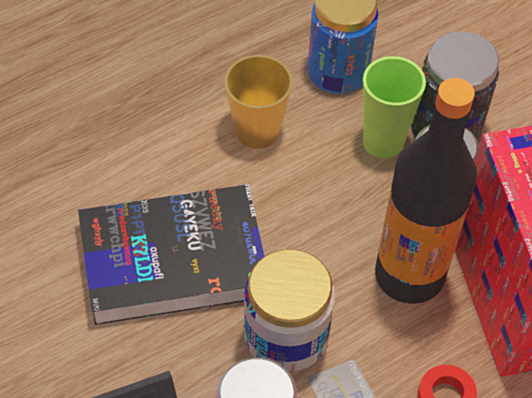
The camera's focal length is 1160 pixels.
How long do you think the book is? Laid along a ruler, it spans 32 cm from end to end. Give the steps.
True span = 32.0 cm, as given
Answer: 32.0 cm
